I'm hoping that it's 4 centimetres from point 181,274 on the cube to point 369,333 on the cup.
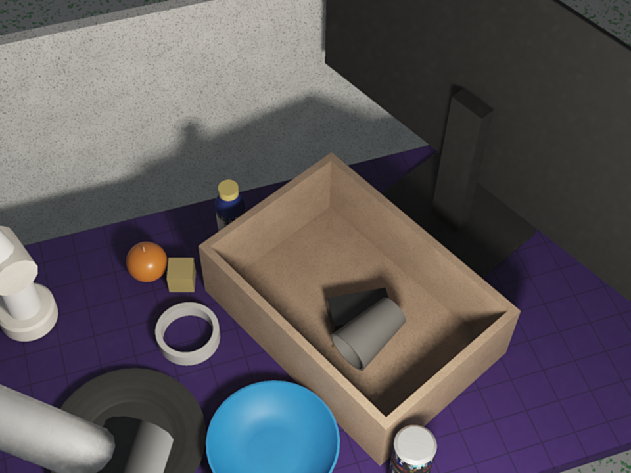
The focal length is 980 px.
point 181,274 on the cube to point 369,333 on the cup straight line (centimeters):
30.5
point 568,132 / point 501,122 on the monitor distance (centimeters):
11.8
